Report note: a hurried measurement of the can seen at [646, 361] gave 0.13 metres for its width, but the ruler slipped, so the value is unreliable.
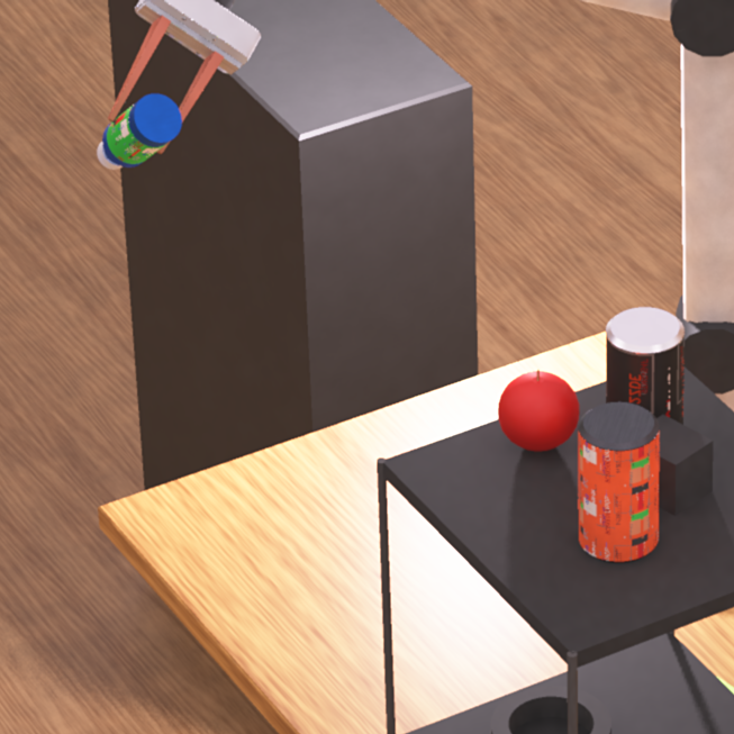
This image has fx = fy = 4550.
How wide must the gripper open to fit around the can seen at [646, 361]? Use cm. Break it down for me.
Depth ~ 382.0 cm
Endpoints: (606, 365), (683, 365)
Size in the image = 683 - 606 = 77 px
Actual size = depth * size in the image / focal length = 382.0 * 77 / 4550 = 6.5 cm
